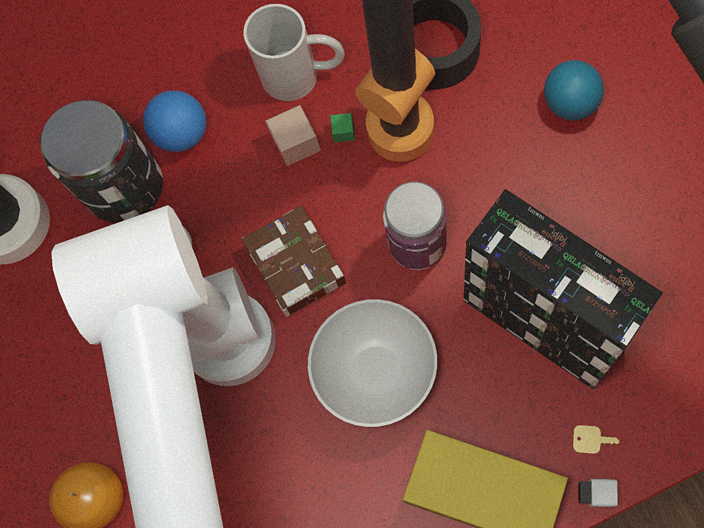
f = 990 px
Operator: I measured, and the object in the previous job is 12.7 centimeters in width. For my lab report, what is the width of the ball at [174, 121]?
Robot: 6.5 centimeters
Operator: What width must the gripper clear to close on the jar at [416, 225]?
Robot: 6.1 centimeters
